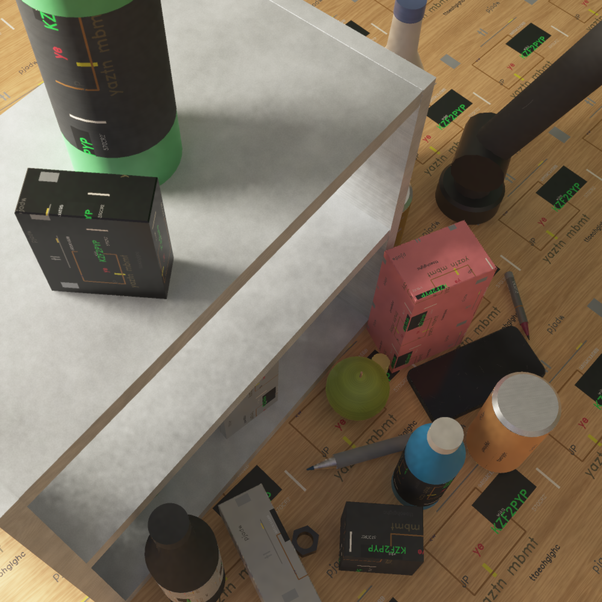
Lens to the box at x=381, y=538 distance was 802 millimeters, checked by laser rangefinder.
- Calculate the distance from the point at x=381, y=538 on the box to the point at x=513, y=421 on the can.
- 179 millimeters.
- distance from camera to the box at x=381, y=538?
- 802 millimeters.
